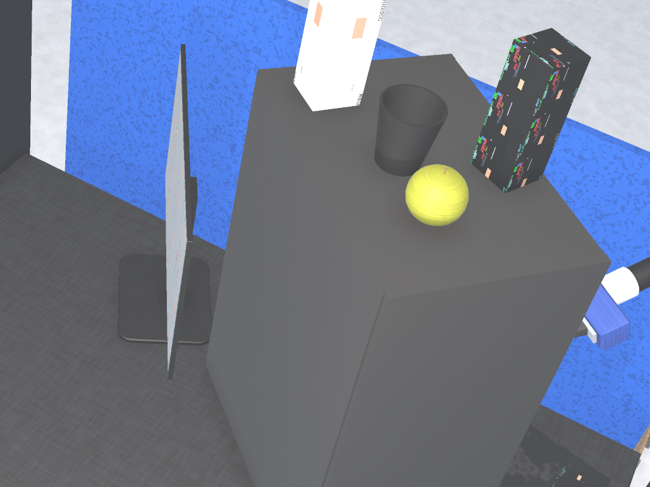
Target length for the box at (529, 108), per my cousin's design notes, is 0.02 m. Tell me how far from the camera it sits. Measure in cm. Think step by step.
Real span ≈ 20.9 cm
Opposite edges: (495, 185), (558, 33)
Apparent span = √((558 − 495)² + (185 − 33)²) = 165 px
Focal length ≈ 1140 px
Depth = focal length × real span ÷ apparent span = 1140 × 20.9 ÷ 165 = 144.4 cm
